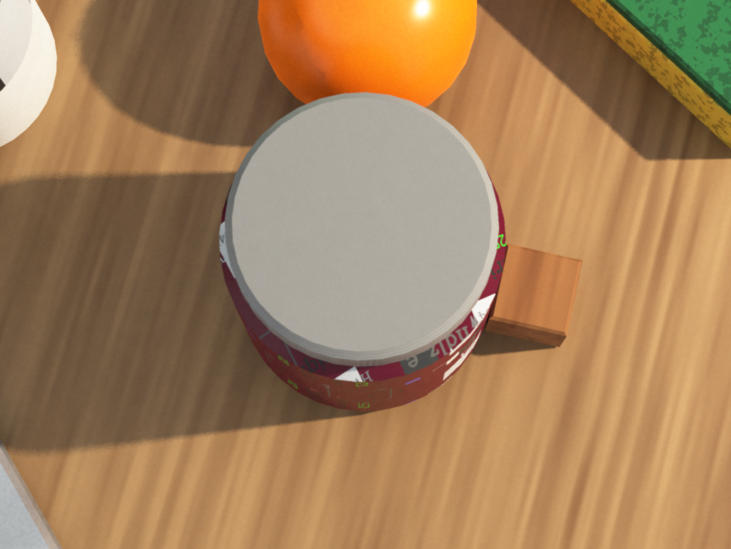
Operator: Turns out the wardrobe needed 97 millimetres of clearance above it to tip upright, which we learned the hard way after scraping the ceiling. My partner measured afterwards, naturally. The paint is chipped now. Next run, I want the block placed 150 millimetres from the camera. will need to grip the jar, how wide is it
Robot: about 75 millimetres
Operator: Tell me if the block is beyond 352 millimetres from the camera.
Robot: yes
